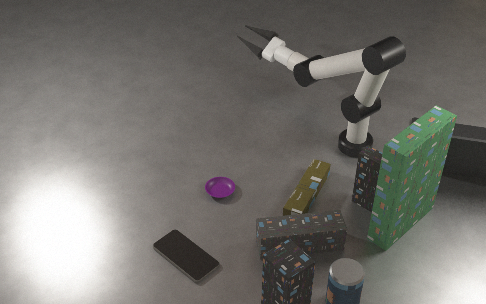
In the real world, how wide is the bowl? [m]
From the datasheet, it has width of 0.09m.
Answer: 0.09m wide.
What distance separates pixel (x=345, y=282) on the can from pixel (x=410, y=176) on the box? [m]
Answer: Straight line: 0.33m.
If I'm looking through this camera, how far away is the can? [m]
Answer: That's 1.65m.
